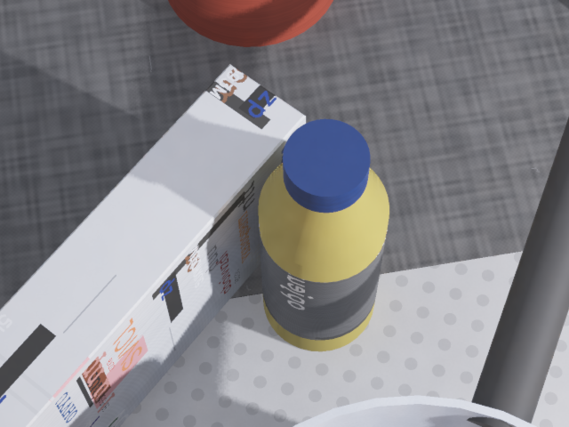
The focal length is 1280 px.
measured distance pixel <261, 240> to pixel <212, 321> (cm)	8.4
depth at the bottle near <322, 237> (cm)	45.6
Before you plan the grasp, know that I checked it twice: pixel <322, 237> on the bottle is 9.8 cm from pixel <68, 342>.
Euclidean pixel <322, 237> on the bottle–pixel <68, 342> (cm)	9.8
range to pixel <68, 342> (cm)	45.8
